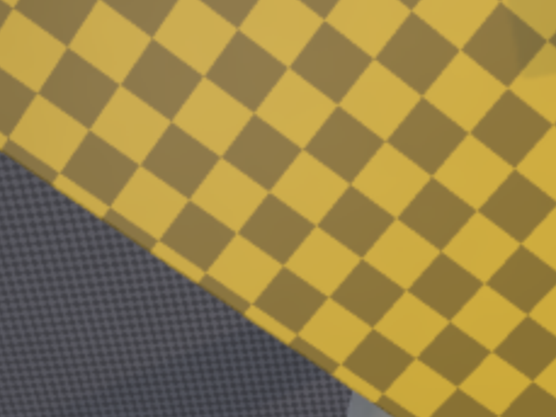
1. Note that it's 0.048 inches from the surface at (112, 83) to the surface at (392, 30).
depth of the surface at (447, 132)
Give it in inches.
around 12.1 inches
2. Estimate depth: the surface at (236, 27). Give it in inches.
around 12.1 inches
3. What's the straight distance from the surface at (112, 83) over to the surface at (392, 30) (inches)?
I think there's been a mix-up: it looks like 3.4 inches, not 0.048 inches.
